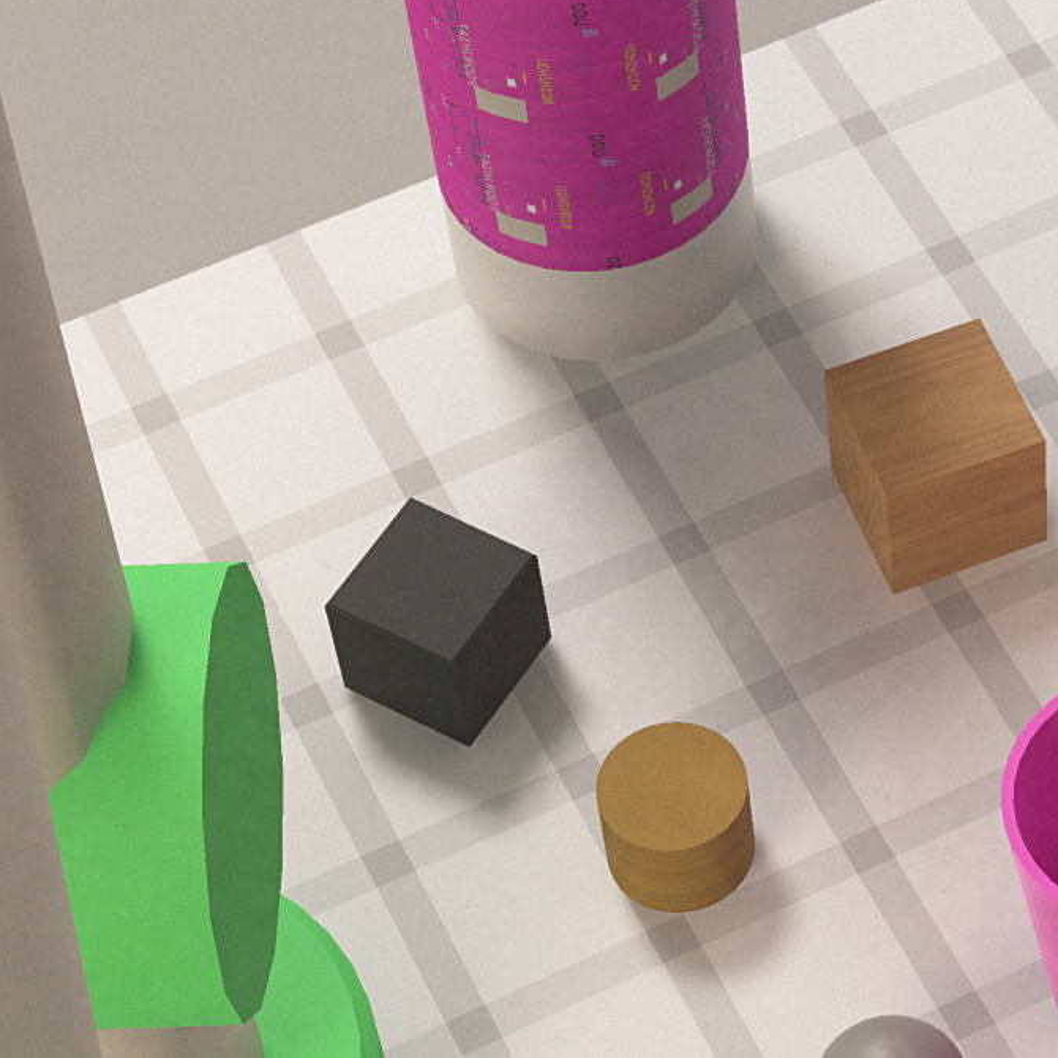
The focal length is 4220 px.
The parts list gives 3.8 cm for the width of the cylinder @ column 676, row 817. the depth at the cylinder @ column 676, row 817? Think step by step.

Physical size ≈ 3.8 cm, as given
Endpoints: (601, 830), (749, 804)
Size in the image = √((749 − 601)² + (830 − 804)²) = 150 px
Distance = focal length × physical size / size in the image = 4220 × 3.8 / 150 = 106.9 cm
